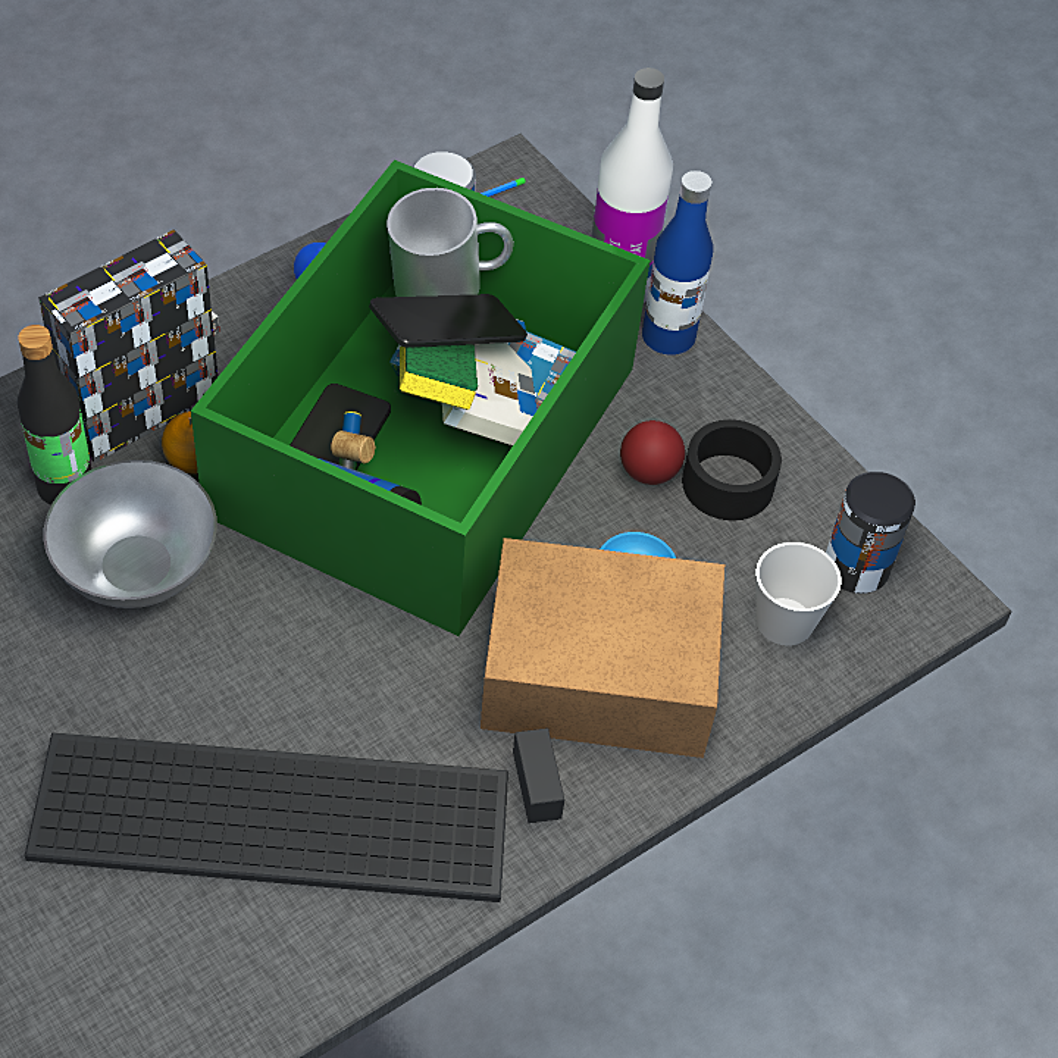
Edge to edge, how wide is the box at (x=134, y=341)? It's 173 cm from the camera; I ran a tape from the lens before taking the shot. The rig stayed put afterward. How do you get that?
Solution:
Distance from the camera: about 173.0 cm, as given
Opposite edges: (68, 379), (210, 307)
Size in the image = sqrt((210 - 68)^2 + (379 - 307)^2) = 159 px
Focal length: about 1940 px
True size = distance from the camera * size in the image / focal length = 173.0 * 159 / 1940 = 14.2 cm
